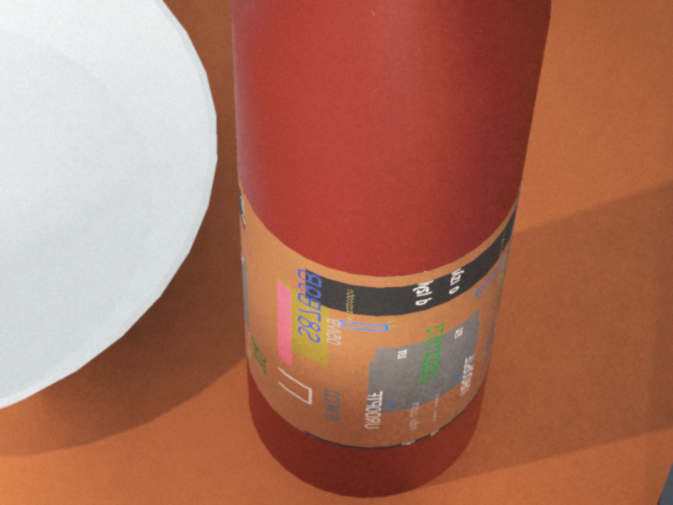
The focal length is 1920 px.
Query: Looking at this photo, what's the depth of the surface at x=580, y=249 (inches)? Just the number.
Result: 29.8
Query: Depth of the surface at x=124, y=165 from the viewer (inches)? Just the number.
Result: 30.3
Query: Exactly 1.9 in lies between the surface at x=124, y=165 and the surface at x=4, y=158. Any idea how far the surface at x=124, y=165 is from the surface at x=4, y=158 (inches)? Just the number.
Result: 1.9
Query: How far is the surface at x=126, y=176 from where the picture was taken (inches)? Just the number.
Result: 30.1
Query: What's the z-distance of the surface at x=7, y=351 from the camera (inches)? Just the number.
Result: 28.4
